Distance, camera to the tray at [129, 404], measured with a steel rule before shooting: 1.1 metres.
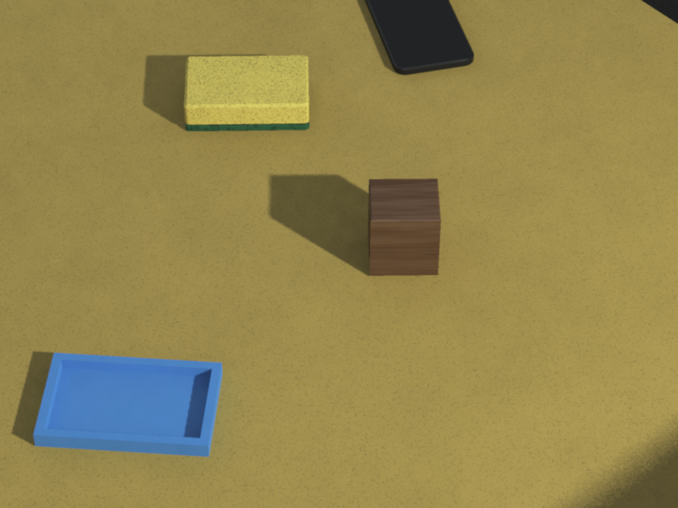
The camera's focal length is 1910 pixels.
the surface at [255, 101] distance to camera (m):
1.26
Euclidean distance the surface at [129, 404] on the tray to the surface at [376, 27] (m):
0.38
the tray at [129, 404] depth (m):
1.1
